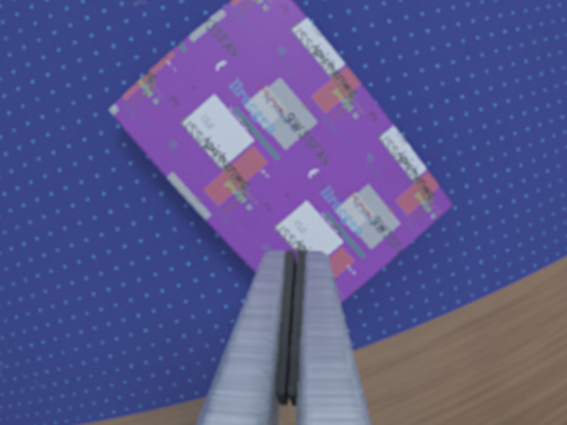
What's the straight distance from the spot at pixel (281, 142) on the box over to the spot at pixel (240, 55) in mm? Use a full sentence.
From the spot at pixel (281, 142) on the box to the spot at pixel (240, 55) it is 36 millimetres.
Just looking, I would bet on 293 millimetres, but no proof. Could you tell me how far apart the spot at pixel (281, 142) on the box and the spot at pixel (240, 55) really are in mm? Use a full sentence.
In the real scene, the spot at pixel (281, 142) on the box and the spot at pixel (240, 55) are separated by 36 millimetres, point to point.
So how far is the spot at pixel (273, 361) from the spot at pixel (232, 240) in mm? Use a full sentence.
The 3D distance between the spot at pixel (273, 361) and the spot at pixel (232, 240) comes to 80 millimetres.
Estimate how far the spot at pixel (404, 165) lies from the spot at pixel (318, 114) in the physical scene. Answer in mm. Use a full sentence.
The spot at pixel (318, 114) and the spot at pixel (404, 165) are 40 millimetres apart.
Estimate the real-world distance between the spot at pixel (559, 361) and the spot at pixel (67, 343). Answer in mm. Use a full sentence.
In the real scene, the spot at pixel (559, 361) and the spot at pixel (67, 343) are separated by 291 millimetres, point to point.
